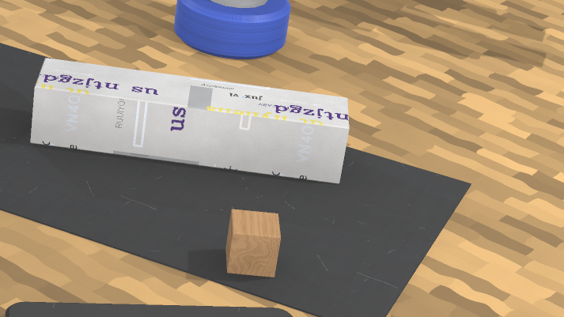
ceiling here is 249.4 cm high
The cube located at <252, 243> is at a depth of 88.3 cm.
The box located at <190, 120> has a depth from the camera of 98.7 cm.
